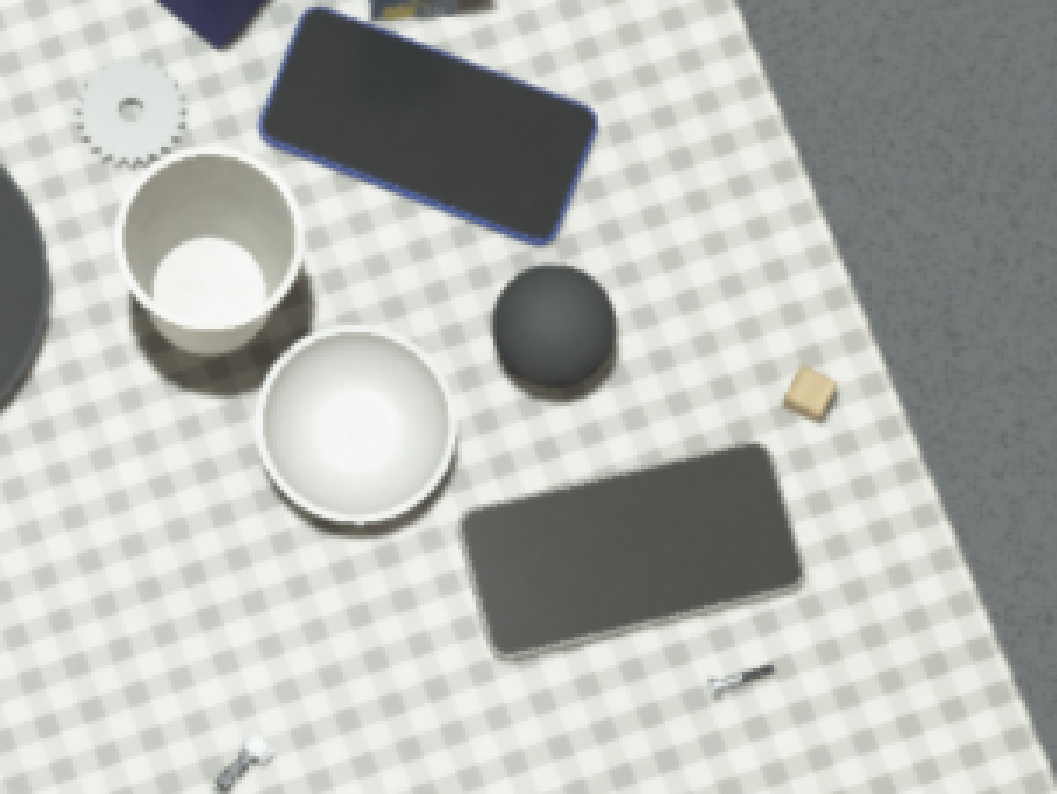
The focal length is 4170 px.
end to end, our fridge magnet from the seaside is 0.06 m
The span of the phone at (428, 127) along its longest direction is 0.15 m.
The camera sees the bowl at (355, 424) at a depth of 1.91 m.
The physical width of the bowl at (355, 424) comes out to 0.09 m.
